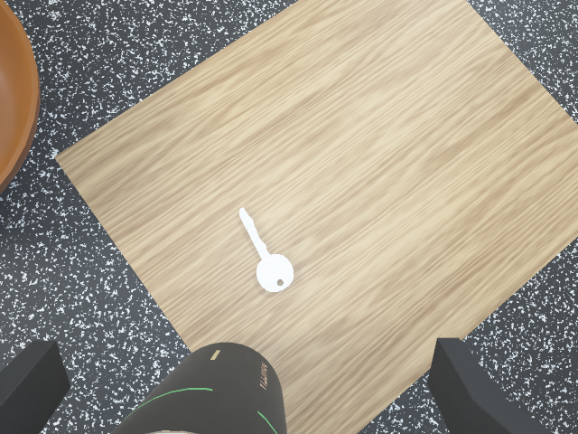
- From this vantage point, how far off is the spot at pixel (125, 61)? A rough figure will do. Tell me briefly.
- Roughly 0.23 metres from the viewpoint.
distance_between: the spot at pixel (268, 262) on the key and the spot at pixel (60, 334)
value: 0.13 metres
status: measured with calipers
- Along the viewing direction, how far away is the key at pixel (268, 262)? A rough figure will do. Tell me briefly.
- The camera is 0.21 metres from the key at pixel (268, 262).
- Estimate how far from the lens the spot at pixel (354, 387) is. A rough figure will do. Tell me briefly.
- 0.21 metres from the camera.
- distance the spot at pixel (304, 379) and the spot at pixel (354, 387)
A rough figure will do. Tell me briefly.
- Straight line: 0.03 metres.
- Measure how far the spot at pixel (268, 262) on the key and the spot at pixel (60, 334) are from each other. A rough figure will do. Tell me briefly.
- 0.13 metres, as you mentioned.
